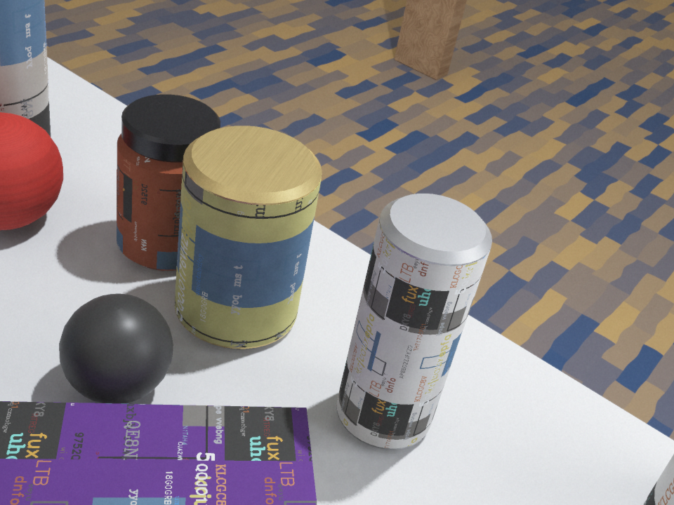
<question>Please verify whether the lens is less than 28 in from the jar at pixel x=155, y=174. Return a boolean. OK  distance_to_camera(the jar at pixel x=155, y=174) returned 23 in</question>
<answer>True</answer>
